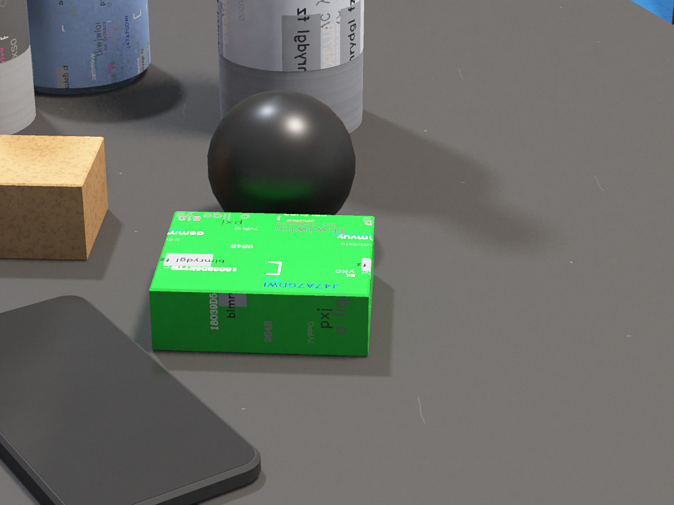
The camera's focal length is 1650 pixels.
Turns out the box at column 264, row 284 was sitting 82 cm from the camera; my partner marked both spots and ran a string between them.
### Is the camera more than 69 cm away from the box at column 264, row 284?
Yes

